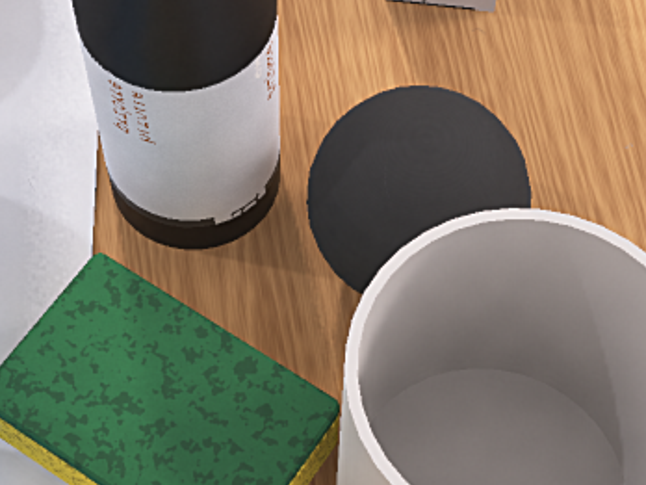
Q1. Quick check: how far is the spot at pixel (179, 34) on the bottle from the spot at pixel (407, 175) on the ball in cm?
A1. 7.7

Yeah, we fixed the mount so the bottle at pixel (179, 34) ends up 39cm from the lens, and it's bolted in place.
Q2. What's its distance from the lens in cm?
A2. 39

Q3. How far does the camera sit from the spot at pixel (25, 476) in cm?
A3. 44.7

